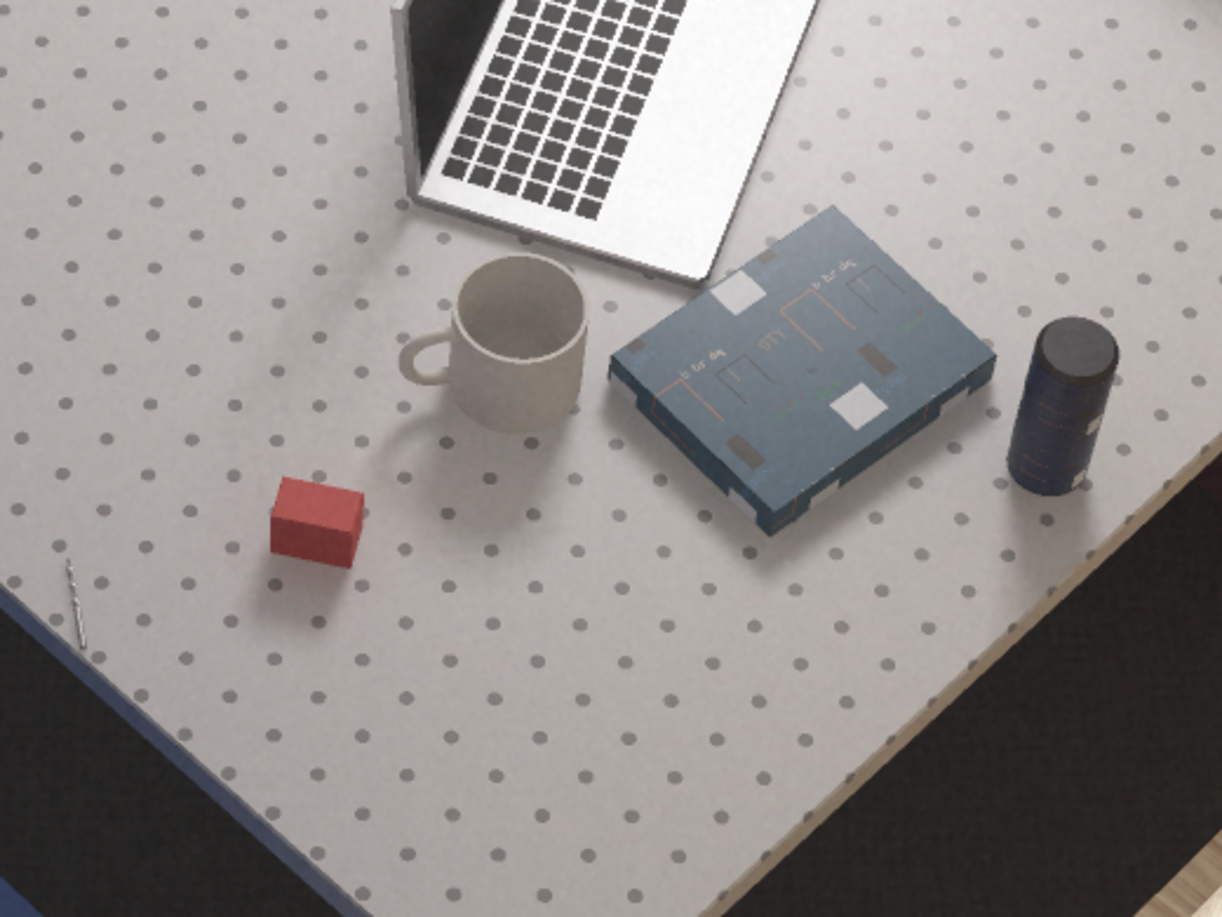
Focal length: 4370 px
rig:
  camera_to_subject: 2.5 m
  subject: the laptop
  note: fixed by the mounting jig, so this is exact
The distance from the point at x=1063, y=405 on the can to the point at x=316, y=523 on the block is 0.39 m.
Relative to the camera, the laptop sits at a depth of 2.5 m.
